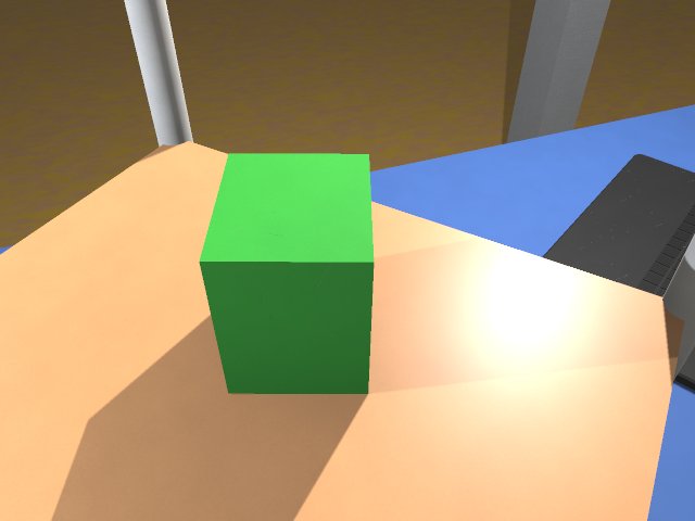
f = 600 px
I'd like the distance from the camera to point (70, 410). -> Approximately 20.6 centimetres.
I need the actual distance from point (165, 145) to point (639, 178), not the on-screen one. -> Estimated: 67.7 centimetres.
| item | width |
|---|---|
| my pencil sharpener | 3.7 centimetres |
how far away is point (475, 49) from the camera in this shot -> About 268.6 centimetres.
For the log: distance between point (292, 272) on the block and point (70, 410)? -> Roughly 9.9 centimetres.
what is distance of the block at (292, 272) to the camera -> The depth is 17.2 centimetres.
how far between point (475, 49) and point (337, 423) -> About 273.7 centimetres.
